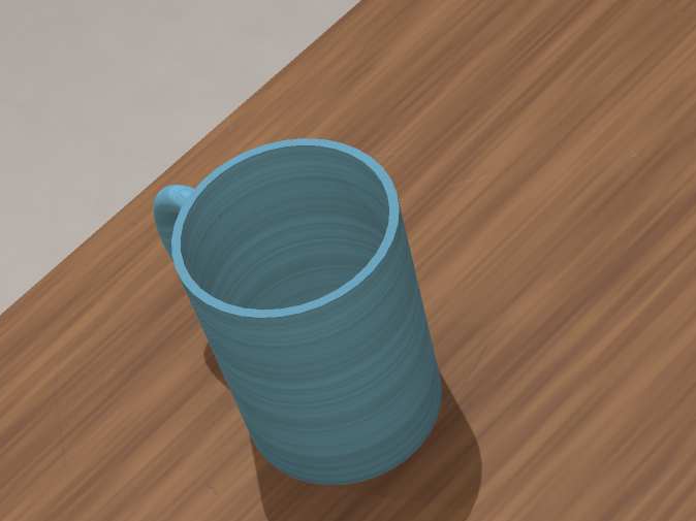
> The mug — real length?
12.3 centimeters
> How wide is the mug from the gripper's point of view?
7 centimeters
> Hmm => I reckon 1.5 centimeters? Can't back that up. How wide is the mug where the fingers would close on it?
7 centimeters
